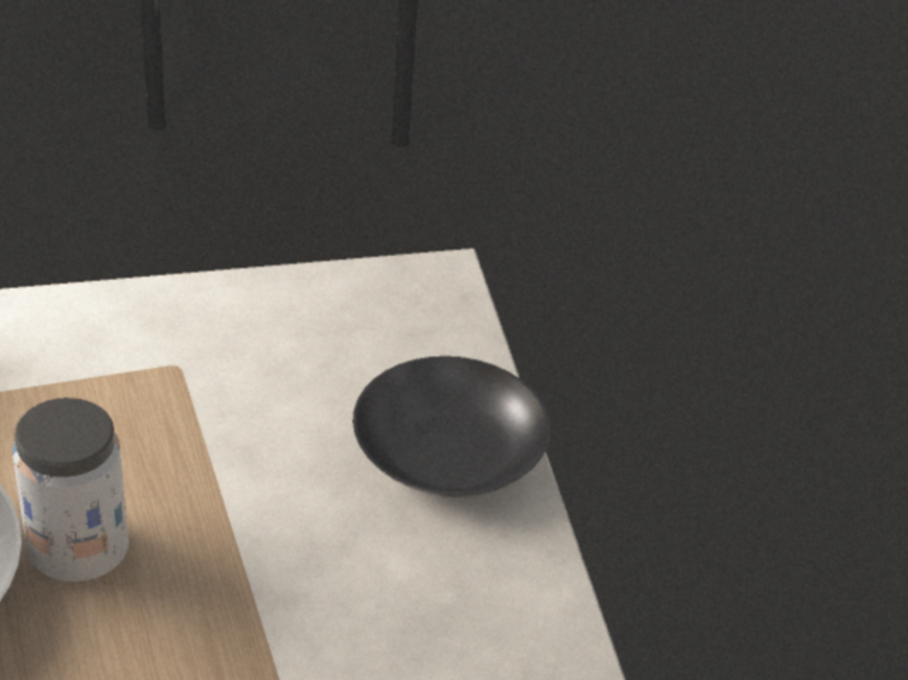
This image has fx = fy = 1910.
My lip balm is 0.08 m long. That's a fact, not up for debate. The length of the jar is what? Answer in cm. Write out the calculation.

Distance: about 140.3 cm
Edge pixels: (60, 399), (82, 580)
Size in the image = sqrt((82 - 60)^2 + (580 - 399)^2) = 182 px
Actual size = distance * size in the image / focal length = 140.3 * 182 / 1910 = 13.4 cm
